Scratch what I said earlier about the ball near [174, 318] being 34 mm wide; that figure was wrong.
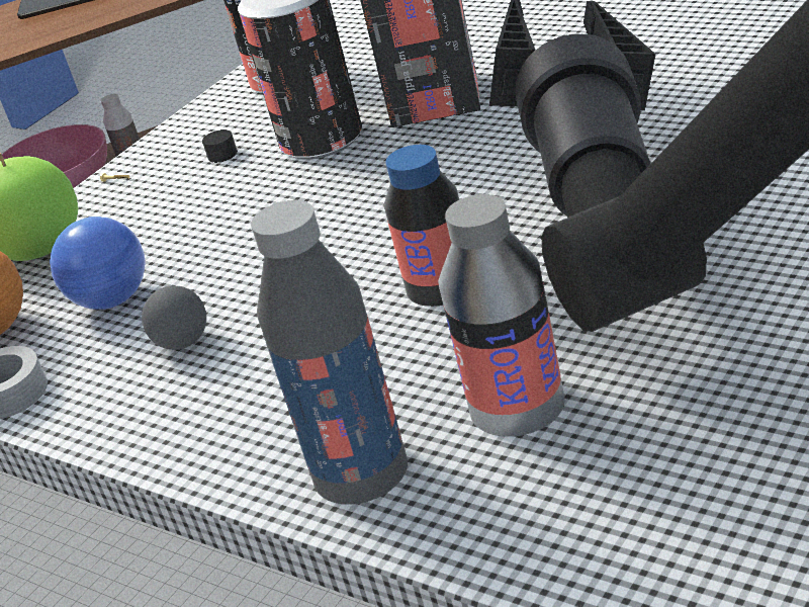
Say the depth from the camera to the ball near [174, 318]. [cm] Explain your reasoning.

Real size ≈ 3.9 cm
Edges: (151, 340), (196, 295)
Apparent size = √((196 − 151)² + (340 − 295)²) = 64 px
Focal length ≈ 1350 px
Distance = focal length × real size ÷ apparent size = 1350 × 3.9 ÷ 64 = 82.3 cm
